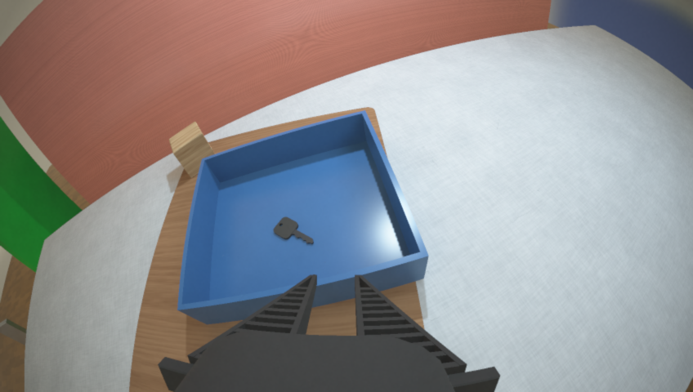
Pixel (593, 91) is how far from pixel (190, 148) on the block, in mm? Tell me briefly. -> Estimated: 726 mm.
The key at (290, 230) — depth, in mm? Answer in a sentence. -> The depth is 284 mm.
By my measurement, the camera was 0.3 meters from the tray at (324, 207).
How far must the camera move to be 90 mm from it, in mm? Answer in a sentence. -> That comes to 210 mm.
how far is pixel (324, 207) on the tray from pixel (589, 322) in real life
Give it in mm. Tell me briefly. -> 299 mm
